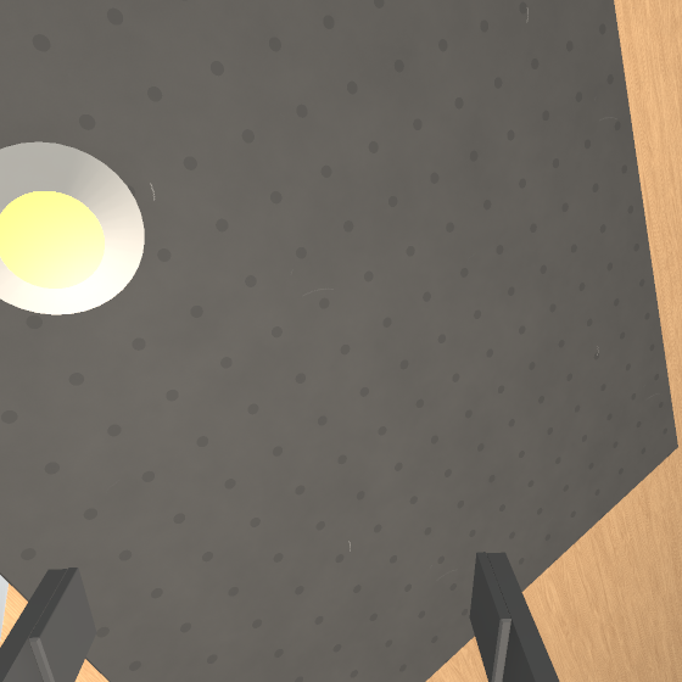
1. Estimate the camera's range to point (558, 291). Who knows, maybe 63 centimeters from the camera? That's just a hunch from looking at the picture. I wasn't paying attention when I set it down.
56.2 centimeters
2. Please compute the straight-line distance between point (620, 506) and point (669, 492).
35.5 centimeters
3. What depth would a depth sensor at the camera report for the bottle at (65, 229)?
16.4 centimeters
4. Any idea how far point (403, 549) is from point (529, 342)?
25.5 centimeters
